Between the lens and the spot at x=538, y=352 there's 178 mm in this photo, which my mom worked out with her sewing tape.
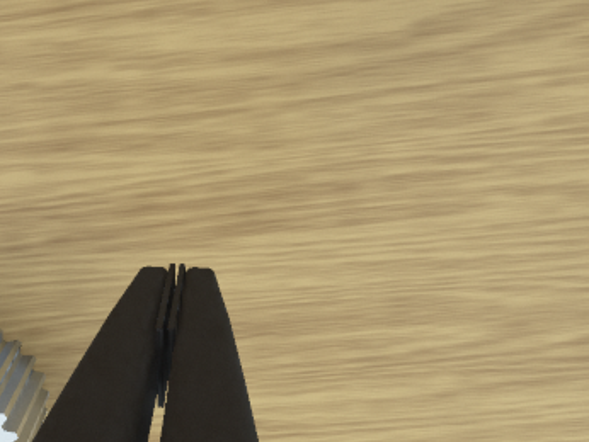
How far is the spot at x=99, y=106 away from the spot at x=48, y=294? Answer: About 55 mm
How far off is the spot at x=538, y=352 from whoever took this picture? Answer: 178 mm
